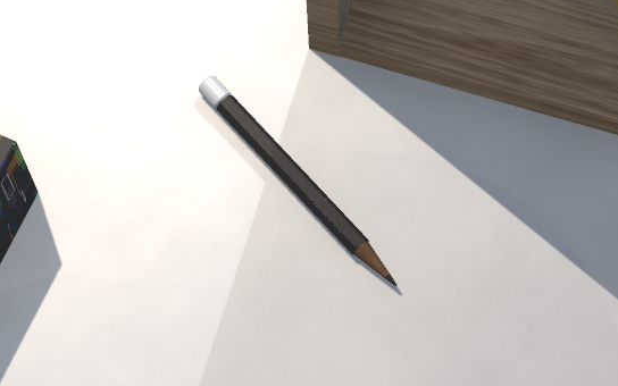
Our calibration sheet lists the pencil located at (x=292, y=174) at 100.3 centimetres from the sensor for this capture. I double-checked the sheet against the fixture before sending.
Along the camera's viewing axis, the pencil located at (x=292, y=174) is 100.3 centimetres out.
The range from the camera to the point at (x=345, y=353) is 98.3 centimetres.
